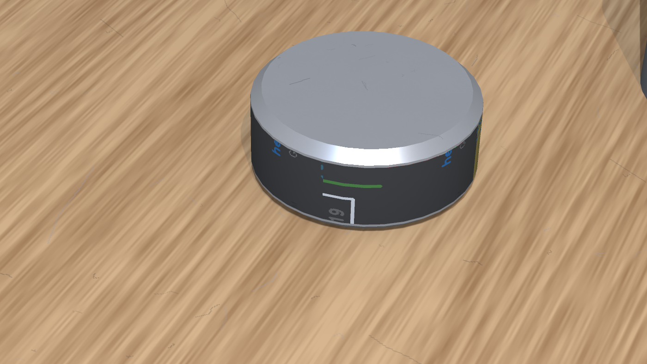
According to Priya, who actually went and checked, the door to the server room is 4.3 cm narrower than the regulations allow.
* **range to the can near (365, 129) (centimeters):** 52.9
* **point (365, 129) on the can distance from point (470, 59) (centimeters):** 11.7
